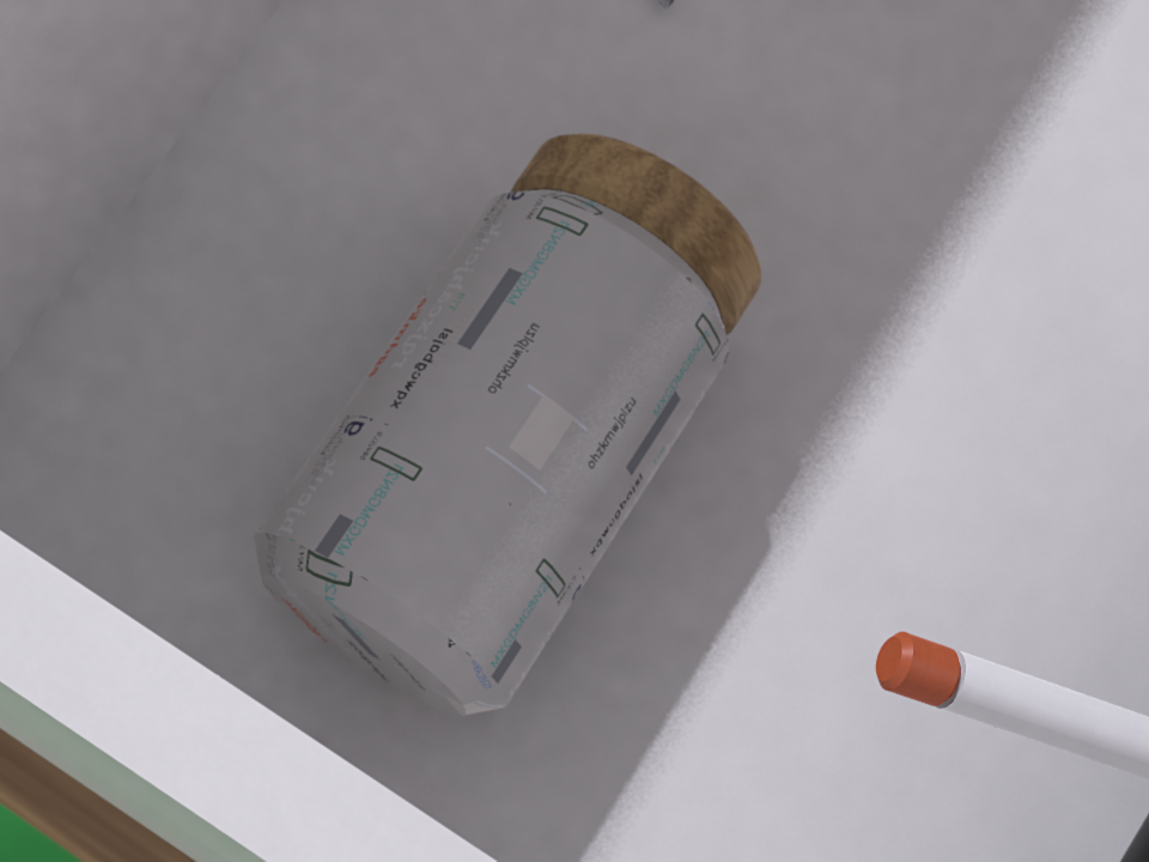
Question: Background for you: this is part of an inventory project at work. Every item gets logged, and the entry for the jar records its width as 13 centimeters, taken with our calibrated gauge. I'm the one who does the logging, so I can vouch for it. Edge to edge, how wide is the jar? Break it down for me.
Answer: True size = 13.0 cm (given)
So the width is 13.0 cm.
